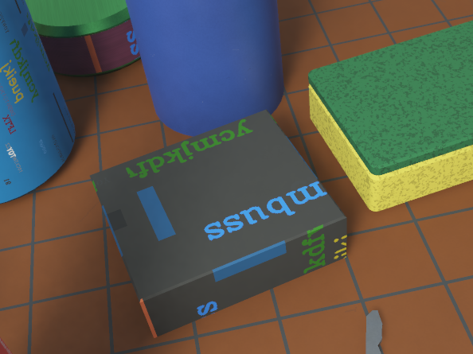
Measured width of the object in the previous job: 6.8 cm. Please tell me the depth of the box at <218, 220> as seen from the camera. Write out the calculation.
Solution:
Real span: about 8.7 cm
Opposite edges: (122, 256), (317, 178)
Apparent span = sqrt((317 - 122)^2 + (256 - 178)^2) = 210 px
Focal length: about 670 px
Distance from the camera = focal length * real span / apparent span = 670 * 8.7 / 210 = 27.8 cm
